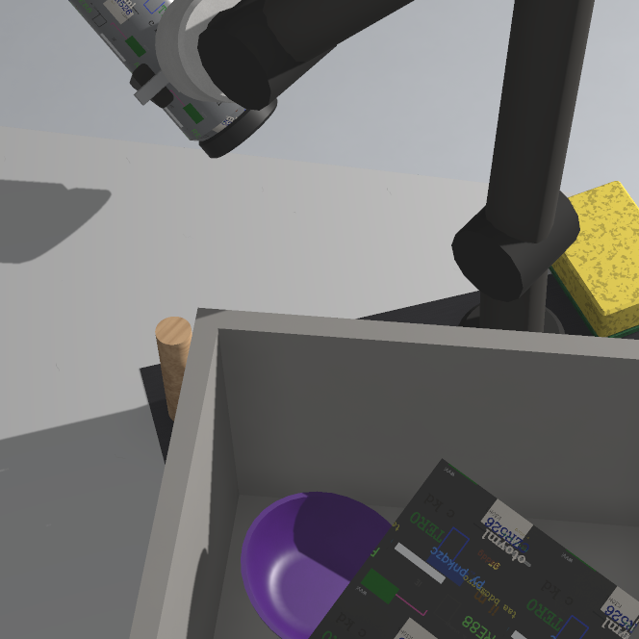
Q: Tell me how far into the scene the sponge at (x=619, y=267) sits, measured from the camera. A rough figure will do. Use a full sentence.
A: The distance between the lens and the sponge at (x=619, y=267) is 54 inches.
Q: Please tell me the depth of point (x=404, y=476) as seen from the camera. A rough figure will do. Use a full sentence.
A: The distance between the lens and point (x=404, y=476) is 50 inches.
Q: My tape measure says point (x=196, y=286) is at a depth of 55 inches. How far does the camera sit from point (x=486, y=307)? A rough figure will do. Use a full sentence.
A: The z-distance from the camera to point (x=486, y=307) is 50 inches.
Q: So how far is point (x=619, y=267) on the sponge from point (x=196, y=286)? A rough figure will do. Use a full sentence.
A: Measured point to point, point (x=619, y=267) on the sponge and point (x=196, y=286) are 11 inches apart.
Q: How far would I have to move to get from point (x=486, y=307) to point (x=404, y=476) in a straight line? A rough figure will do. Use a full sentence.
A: A string stretched from point (x=486, y=307) to point (x=404, y=476) would measure 5 inches.
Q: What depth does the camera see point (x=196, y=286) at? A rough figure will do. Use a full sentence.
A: Along the camera's viewing axis, point (x=196, y=286) is 55 inches out.
